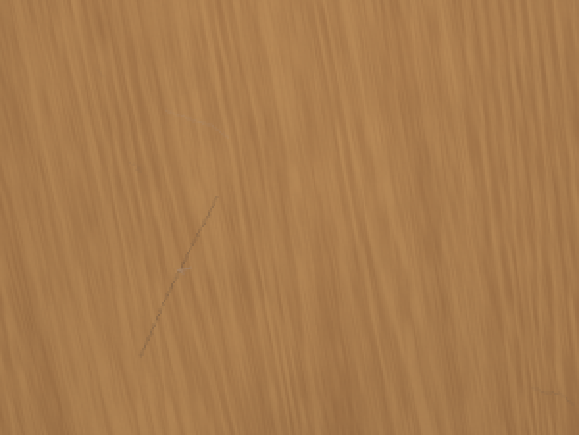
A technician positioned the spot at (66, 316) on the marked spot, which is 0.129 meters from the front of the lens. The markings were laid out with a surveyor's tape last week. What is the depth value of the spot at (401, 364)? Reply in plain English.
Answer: The camera is 0.138 meters from the spot at (401, 364).
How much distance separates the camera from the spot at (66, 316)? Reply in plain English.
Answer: I'll go with the given 0.129 meters.
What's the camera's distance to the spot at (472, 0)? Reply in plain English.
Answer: It's 0.131 meters away.
